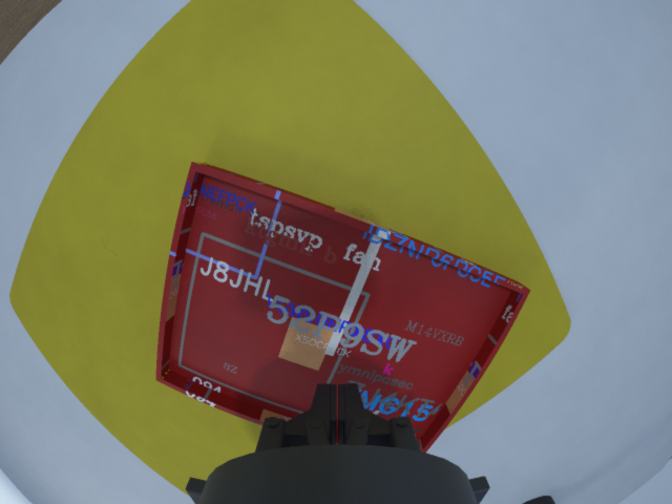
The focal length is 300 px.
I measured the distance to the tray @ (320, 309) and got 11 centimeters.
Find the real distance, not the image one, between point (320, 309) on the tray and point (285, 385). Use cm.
4 cm
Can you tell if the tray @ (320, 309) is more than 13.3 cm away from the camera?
No
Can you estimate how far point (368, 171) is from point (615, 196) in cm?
12.3 cm
